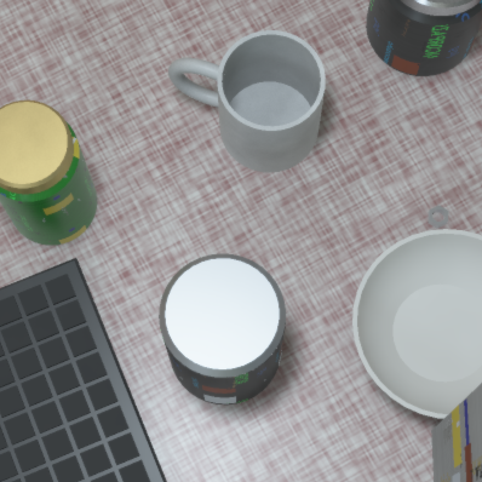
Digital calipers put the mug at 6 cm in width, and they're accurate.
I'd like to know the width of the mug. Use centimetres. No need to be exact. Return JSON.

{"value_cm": 6}

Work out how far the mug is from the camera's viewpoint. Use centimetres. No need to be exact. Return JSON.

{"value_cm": 66}

